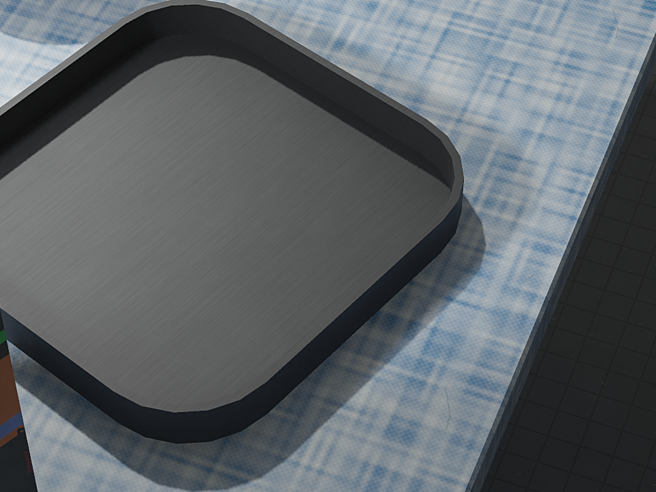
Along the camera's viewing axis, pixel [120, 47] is 99.4 cm out.
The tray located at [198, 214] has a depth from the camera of 92.7 cm.
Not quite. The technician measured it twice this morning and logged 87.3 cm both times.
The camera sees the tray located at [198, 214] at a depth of 87.3 cm.
